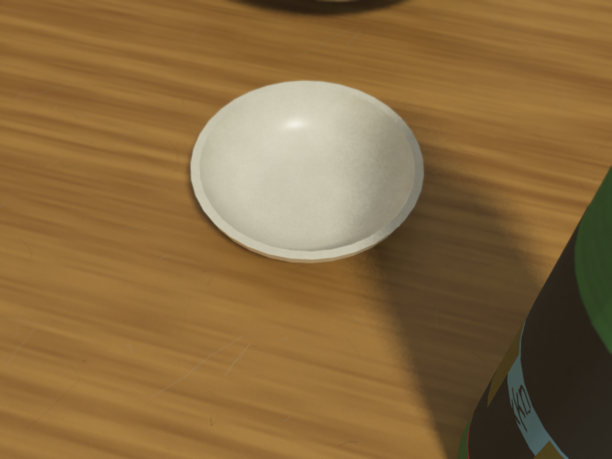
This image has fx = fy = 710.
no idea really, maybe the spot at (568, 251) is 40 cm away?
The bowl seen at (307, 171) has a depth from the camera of 26 cm.
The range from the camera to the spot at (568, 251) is 13 cm.
